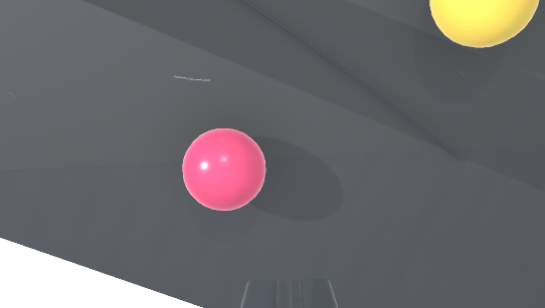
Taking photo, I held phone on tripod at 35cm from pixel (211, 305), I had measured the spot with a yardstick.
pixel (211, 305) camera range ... 35cm
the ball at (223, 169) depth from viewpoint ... 27cm
